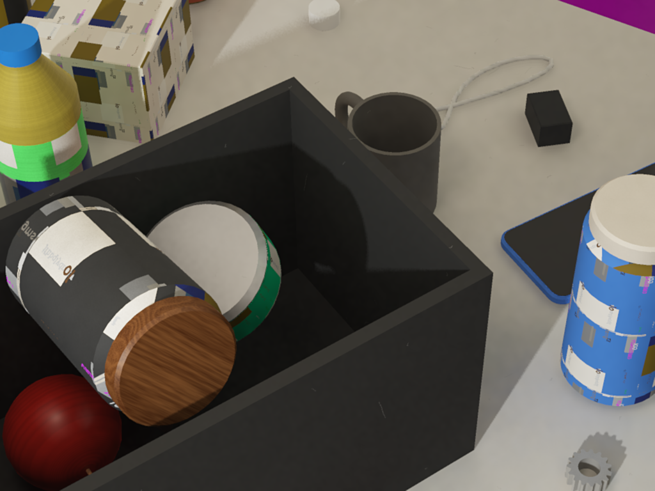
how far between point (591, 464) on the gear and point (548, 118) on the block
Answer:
30.2cm
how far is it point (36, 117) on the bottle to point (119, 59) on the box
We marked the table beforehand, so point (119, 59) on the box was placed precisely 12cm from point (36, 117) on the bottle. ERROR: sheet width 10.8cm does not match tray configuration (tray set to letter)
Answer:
12cm
